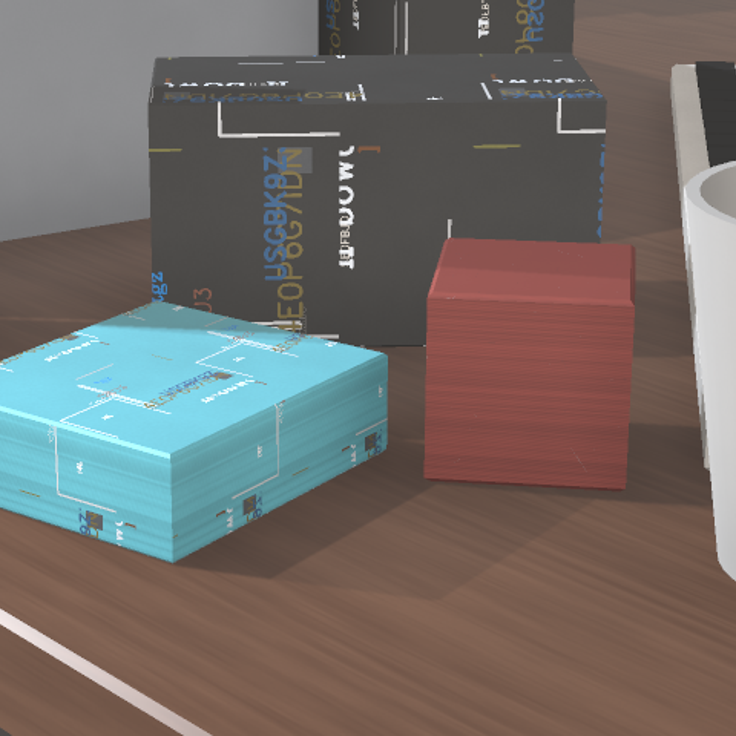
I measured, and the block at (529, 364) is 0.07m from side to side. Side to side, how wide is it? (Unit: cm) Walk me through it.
Actual size = 7.0 cm (given)
So the width is 7.0 cm.
